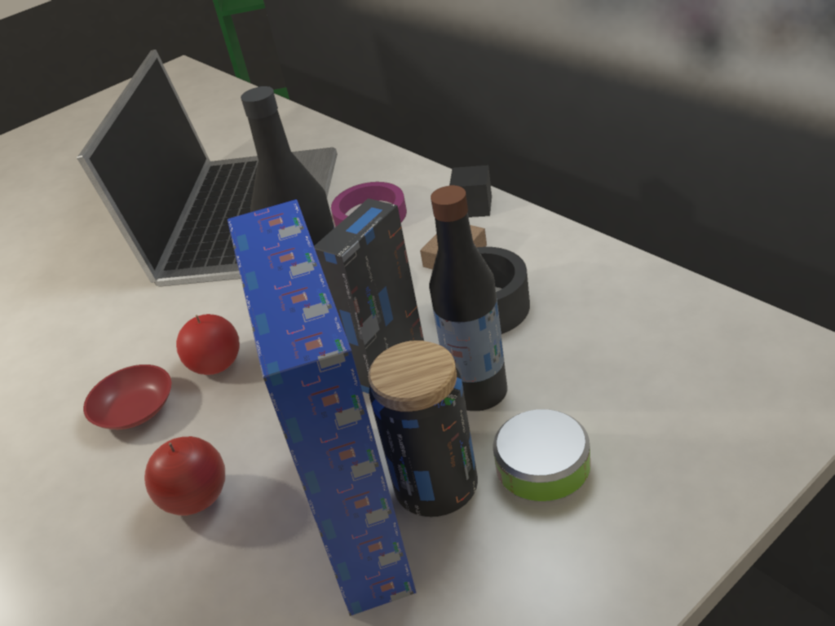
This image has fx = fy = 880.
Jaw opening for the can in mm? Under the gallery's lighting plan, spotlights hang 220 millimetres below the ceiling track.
82 millimetres or so.
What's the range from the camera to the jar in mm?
Depth: 693 millimetres.
